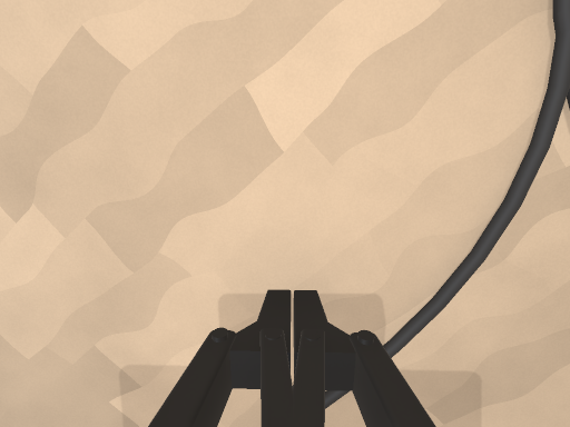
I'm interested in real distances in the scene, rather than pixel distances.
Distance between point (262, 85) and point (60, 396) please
As the crow flies, point (262, 85) to point (60, 396) is 17.2 cm.

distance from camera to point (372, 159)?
Point (372, 159) has a depth from the camera of 11.1 cm.

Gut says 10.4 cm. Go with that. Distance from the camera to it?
Relative to the camera, point (372, 159) sits at a depth of 11.1 cm.

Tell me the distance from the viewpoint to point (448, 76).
Seen from the camera, point (448, 76) lies at a depth of 10.3 cm.

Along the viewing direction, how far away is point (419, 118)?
In camera coordinates, point (419, 118) has a depth of 10.7 cm.

